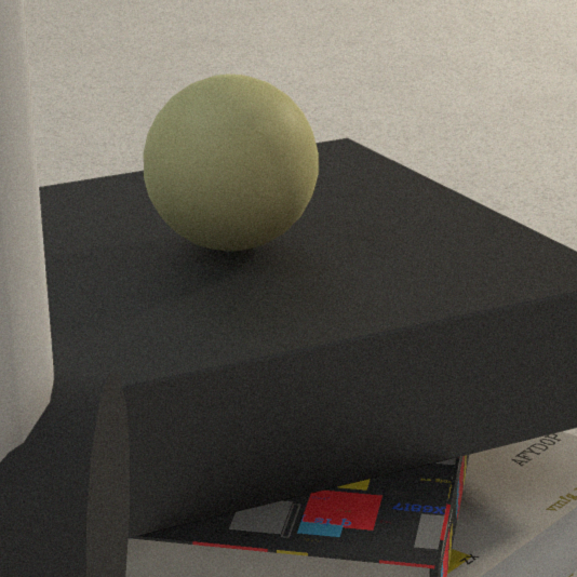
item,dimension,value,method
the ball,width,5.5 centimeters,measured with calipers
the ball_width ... 5.5 centimeters
